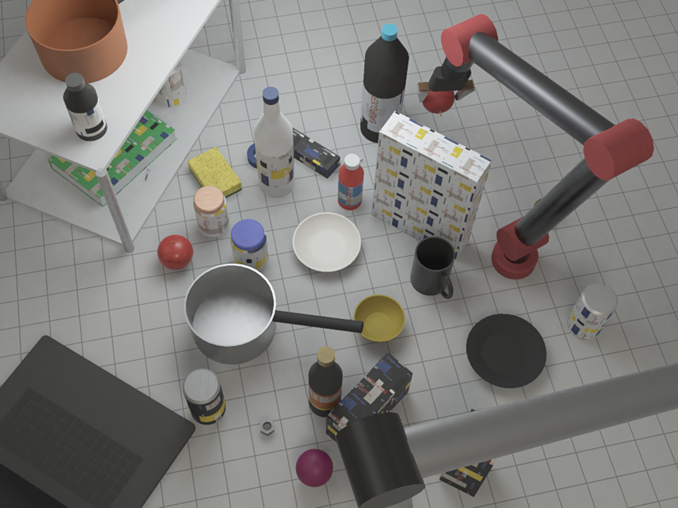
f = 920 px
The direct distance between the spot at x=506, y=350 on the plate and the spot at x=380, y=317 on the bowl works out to 0.25 m.
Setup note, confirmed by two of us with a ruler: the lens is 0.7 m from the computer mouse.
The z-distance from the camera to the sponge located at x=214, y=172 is 1.92 m.
